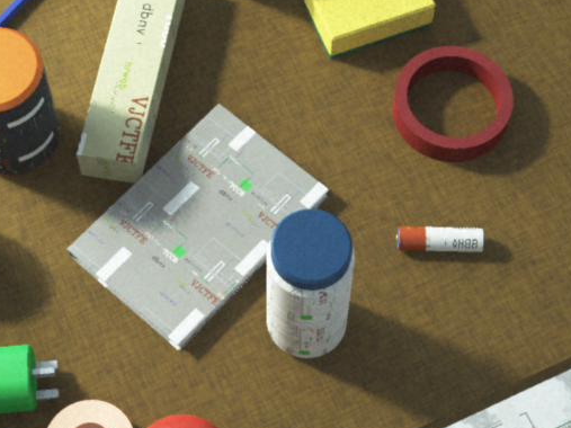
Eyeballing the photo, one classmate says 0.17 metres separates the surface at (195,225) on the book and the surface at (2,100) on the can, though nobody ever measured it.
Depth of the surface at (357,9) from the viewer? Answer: 1.178 metres.
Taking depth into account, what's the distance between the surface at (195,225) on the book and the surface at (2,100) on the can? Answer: 0.178 metres.
